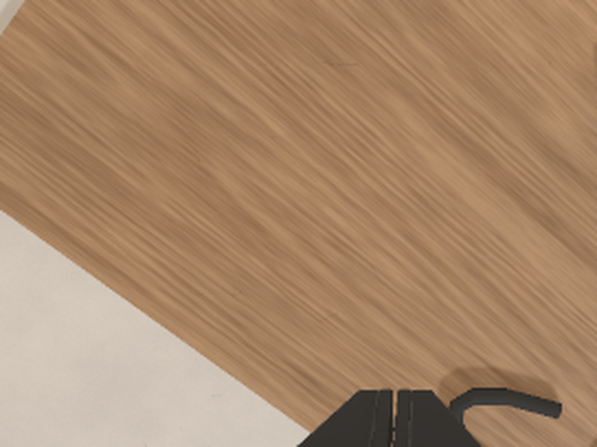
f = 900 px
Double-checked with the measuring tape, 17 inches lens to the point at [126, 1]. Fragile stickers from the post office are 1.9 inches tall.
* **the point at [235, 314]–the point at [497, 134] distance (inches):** 6.4
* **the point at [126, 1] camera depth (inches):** 17
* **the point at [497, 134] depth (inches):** 17
